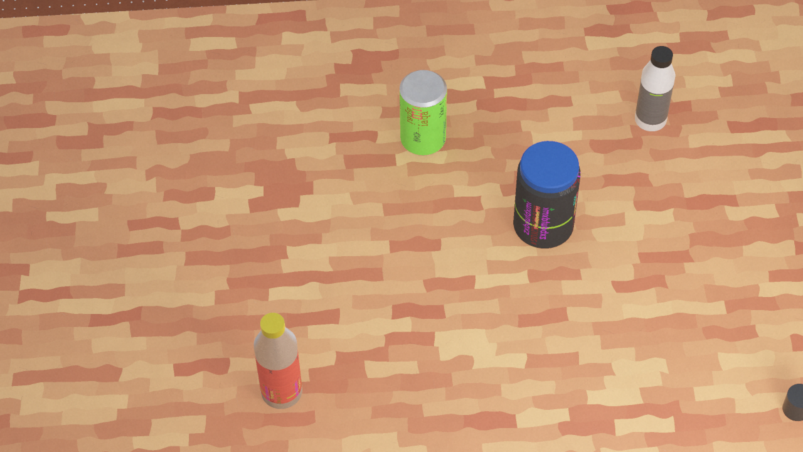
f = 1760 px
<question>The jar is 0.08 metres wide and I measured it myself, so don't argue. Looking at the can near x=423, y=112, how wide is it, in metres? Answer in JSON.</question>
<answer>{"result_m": 0.06}</answer>
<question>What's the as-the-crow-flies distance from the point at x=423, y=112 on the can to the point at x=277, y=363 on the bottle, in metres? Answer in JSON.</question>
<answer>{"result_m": 0.43}</answer>
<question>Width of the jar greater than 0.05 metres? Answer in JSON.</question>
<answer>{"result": true}</answer>
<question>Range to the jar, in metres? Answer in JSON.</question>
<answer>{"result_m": 2.24}</answer>
